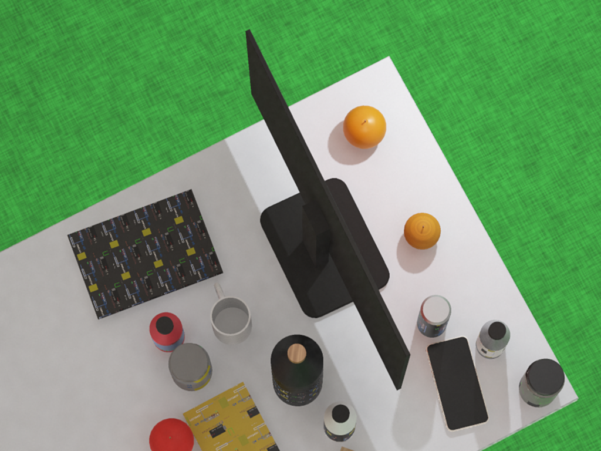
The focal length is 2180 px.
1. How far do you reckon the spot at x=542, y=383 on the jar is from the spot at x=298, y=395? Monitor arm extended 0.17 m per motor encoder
About 0.41 m.
